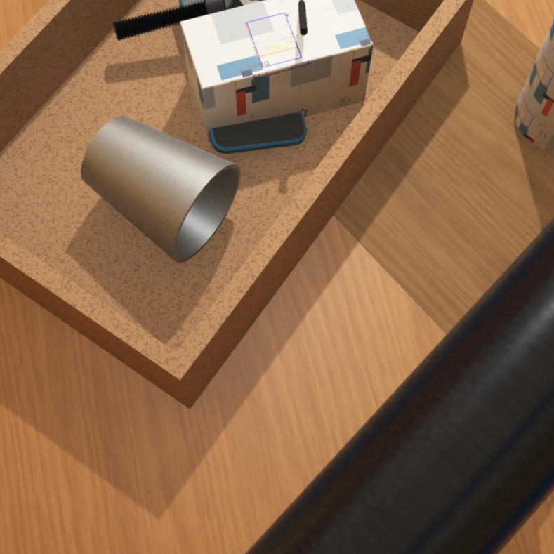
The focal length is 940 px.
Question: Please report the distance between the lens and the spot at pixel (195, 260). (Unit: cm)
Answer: 70.7

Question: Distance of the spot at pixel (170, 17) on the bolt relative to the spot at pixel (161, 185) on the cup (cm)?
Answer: 17.1

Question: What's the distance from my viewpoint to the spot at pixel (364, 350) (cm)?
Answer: 68.5

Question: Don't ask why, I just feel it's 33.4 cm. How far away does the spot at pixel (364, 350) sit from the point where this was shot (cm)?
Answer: 68.5

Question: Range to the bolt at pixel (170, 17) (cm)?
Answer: 74.1

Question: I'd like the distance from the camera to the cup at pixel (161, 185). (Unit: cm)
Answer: 64.6

